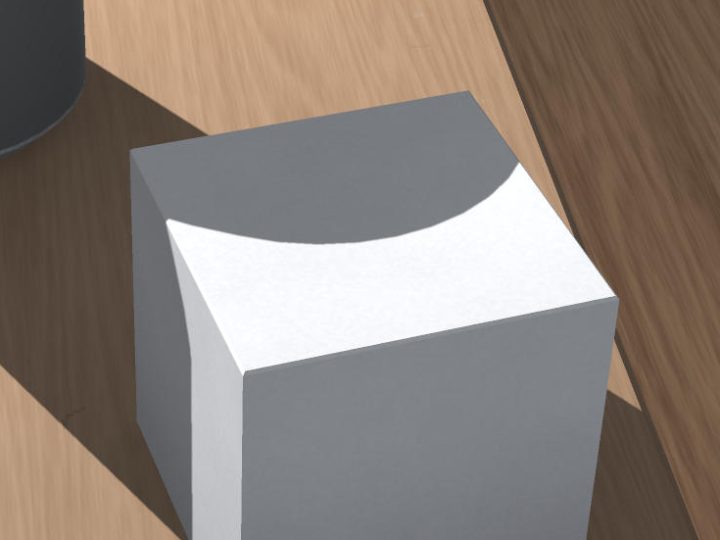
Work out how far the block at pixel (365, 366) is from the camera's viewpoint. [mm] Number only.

323

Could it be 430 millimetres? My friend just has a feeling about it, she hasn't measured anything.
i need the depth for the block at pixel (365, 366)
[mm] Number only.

323

